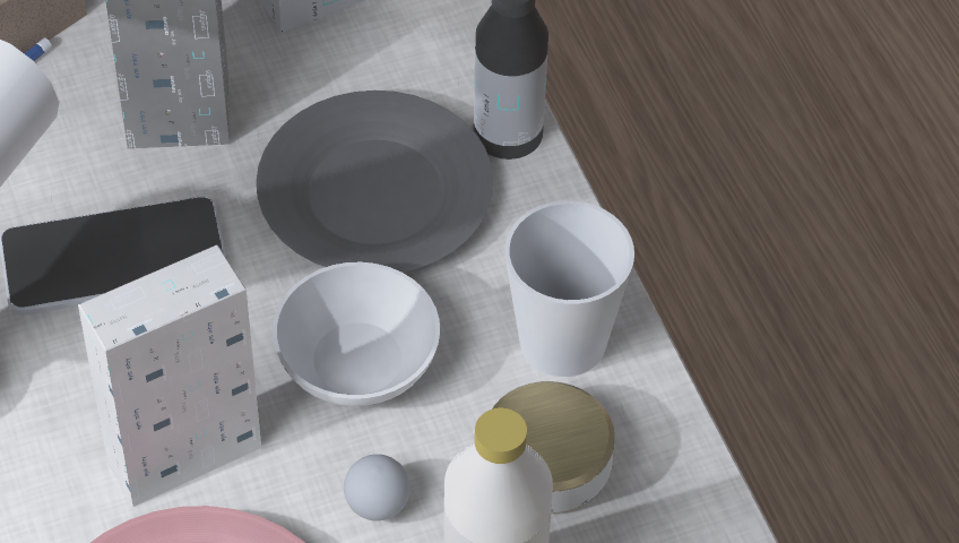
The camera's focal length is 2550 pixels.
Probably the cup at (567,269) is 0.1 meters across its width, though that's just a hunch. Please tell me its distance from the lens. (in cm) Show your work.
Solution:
Physical span ≈ 7.6 cm
Endpoints: (508, 269), (619, 305)
Span in the image = √((619 - 508)² + (305 - 269)²) = 117 px
Depth = focal length × physical span / span in the image = 2550 × 7.6 / 117 = 165.6 cm
